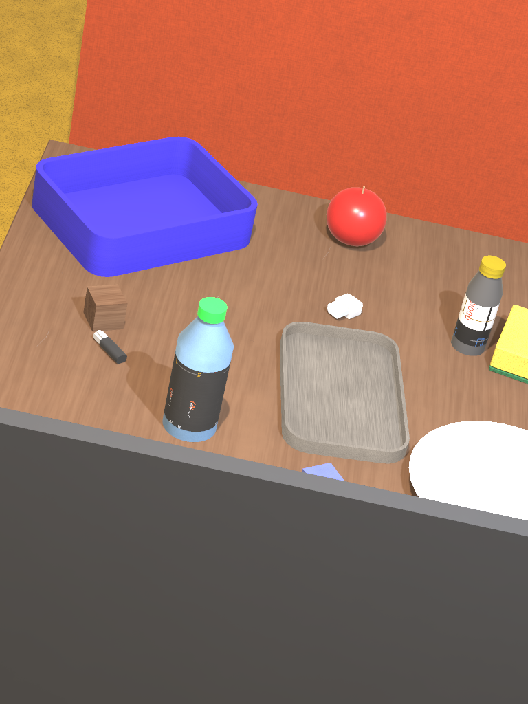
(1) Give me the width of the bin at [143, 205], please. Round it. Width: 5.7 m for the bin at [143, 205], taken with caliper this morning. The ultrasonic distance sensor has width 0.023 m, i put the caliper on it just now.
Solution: Roughly 0.3 m. The 5.7 m figure must have the wrong number or unit.
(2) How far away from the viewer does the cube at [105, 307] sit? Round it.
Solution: approx. 2 m
